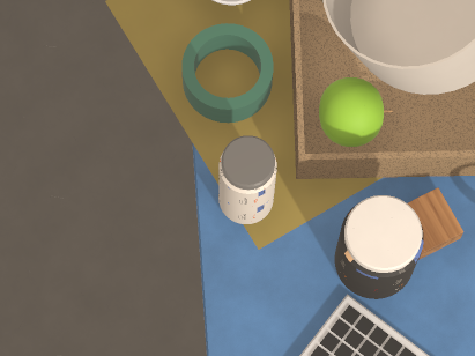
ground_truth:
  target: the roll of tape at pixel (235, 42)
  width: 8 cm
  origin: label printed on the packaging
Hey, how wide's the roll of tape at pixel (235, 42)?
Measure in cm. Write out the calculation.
Physical size ≈ 8.0 cm (as stated)
Answer: 8.0 cm
